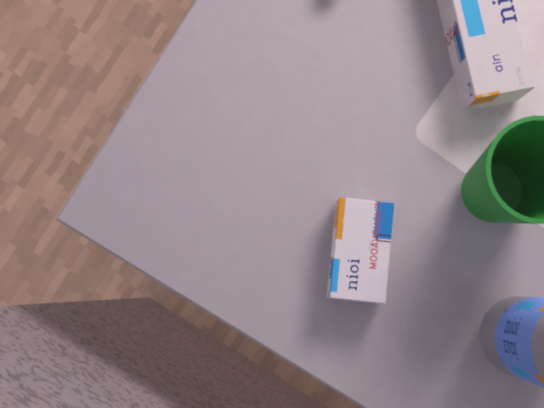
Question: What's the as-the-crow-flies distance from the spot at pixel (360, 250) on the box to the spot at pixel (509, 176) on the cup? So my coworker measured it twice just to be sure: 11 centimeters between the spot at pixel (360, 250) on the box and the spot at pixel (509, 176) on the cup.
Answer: 11 centimeters.

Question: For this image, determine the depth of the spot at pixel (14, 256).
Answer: Approximately 108.8 centimeters.

